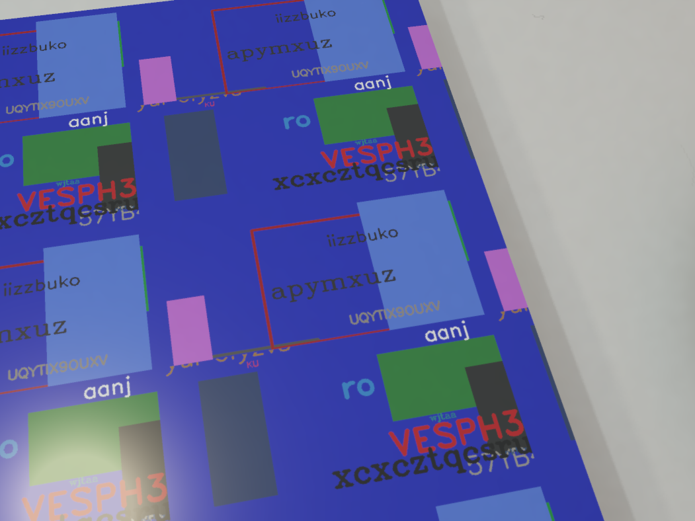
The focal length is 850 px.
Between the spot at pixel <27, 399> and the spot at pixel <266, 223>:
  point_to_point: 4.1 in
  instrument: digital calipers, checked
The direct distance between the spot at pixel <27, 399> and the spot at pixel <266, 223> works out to 4.1 in.
